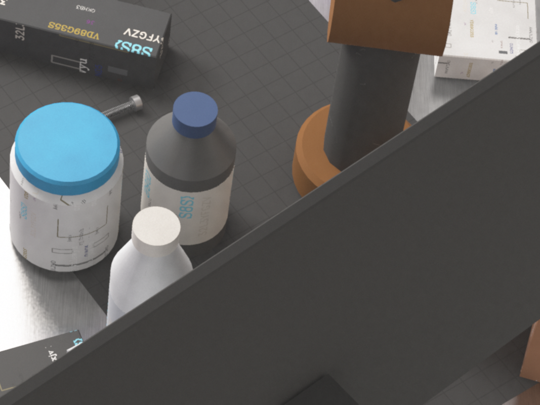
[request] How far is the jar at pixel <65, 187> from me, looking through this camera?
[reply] Close to 1.6 m.
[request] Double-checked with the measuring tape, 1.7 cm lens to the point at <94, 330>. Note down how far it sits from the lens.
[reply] 1.7 cm can't be right. It looks like about 1.7 m.
